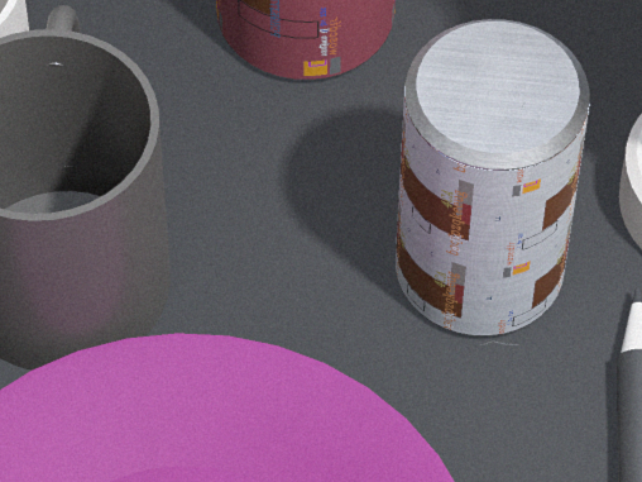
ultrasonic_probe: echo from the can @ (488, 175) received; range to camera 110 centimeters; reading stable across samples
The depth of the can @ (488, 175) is 110 centimeters.
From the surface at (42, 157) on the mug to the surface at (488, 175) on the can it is 22.4 centimeters.
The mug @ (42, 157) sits 121.9 centimeters from the camera.
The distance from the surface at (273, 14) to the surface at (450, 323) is 16.2 centimeters.
